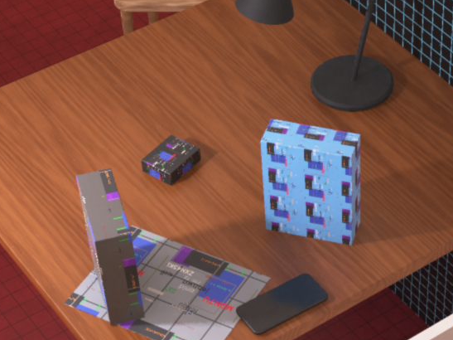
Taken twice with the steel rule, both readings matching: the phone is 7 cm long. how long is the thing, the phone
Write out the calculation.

Physical span ≈ 7.0 cm, as given
No estimate is needed, so the answer is 7.0 cm.
